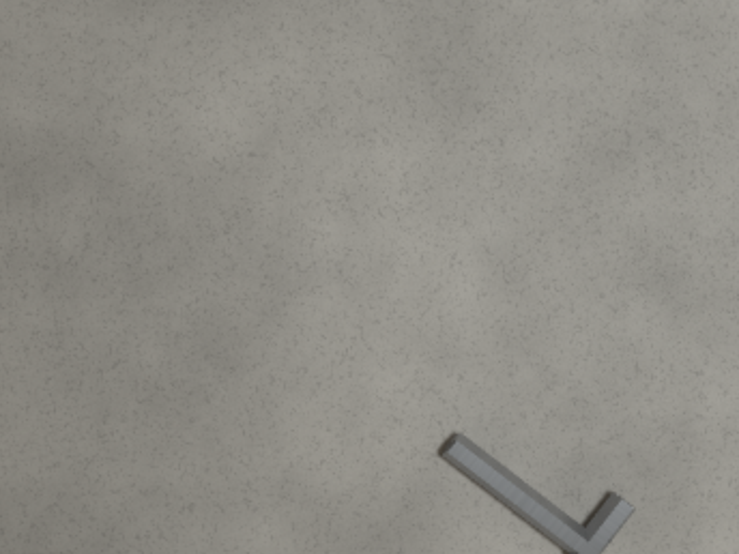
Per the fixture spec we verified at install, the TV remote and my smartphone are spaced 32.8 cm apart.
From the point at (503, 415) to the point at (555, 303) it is 3.6 cm.
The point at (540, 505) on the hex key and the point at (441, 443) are 3.4 cm apart.
